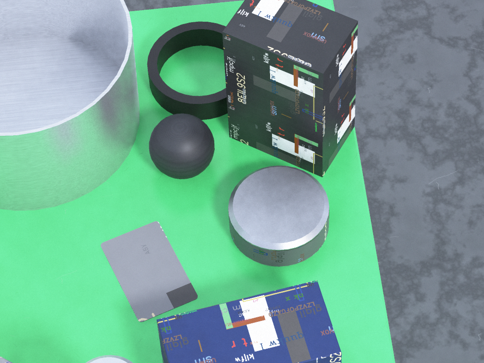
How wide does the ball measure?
0.2 feet
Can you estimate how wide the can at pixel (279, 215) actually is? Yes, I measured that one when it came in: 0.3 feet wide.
0.3 feet
